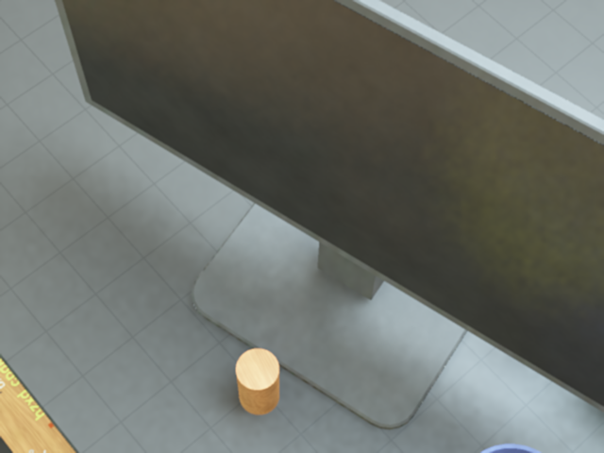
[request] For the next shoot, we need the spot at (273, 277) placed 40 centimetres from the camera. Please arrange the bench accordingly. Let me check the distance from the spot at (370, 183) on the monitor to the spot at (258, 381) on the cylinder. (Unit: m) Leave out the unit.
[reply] 0.197
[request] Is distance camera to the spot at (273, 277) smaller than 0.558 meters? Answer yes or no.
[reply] No.
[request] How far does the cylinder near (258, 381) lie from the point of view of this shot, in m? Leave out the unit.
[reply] 0.849
